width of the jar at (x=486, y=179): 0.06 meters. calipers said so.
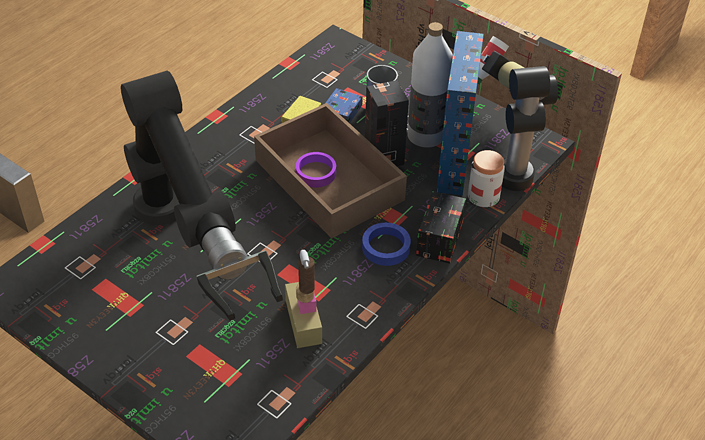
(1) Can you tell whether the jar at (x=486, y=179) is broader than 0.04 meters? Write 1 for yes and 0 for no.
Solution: 1
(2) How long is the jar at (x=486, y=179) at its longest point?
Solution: 0.11 meters.
